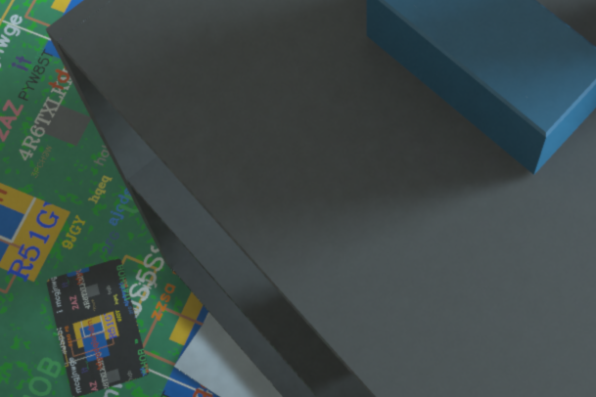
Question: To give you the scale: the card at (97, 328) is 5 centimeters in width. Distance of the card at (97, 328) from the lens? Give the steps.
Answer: True span ~ 5.0 cm, as given
Endpoints: (59, 337), (135, 318)
Span in pixels = sqrt((135 - 59)**2 + (337 - 318)**2) = 78 px
Focal length ~ 1370 px
Depth = focal length * true span / span in pixels = 1370 * 5.0 / 78 = 87.8 cm
